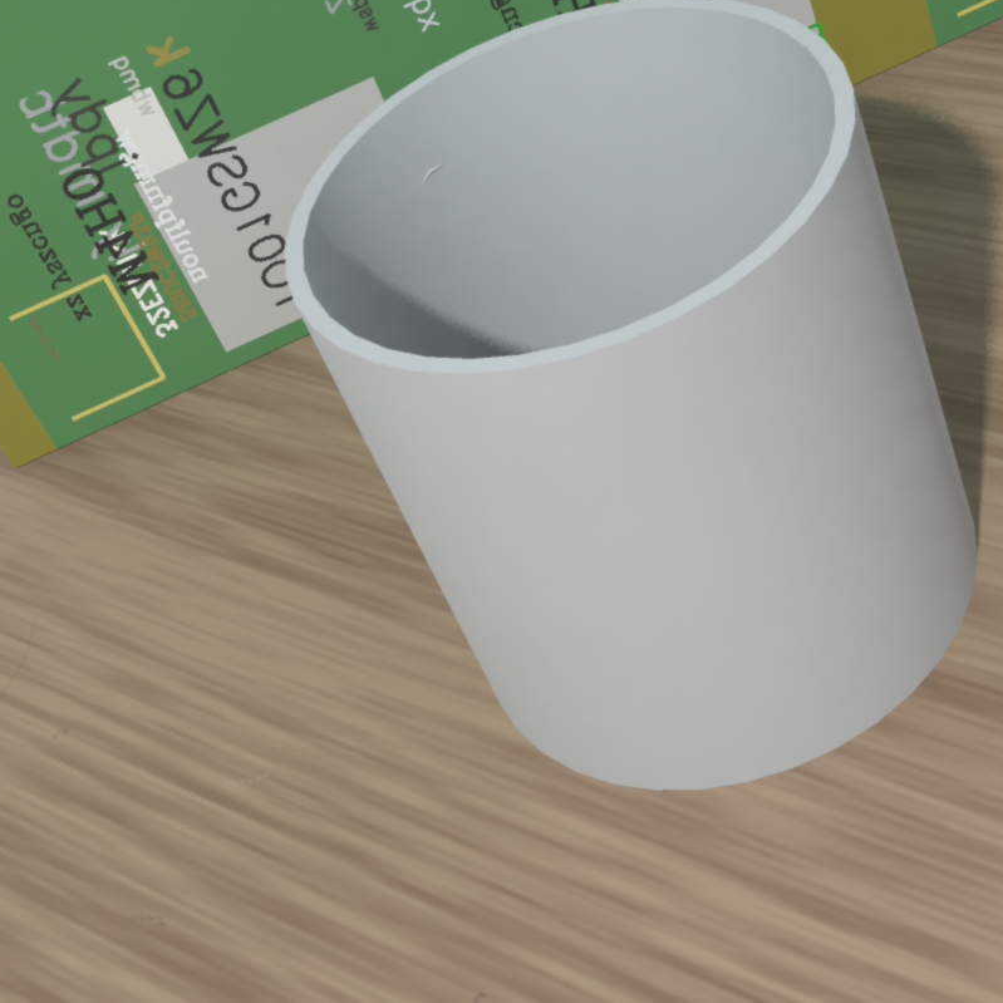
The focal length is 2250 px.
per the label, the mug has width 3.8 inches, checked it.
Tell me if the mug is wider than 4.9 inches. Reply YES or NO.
NO.

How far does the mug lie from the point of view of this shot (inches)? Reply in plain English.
Depth: 14.1 inches.

